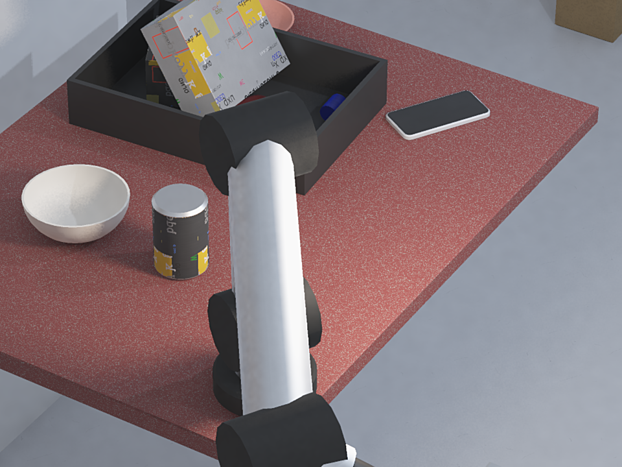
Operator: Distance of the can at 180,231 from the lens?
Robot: 3.58 m.
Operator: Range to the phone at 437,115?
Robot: 3.93 m.
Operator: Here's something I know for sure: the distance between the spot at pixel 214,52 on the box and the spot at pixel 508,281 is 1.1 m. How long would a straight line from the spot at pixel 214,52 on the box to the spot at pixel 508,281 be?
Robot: 1.1 m.
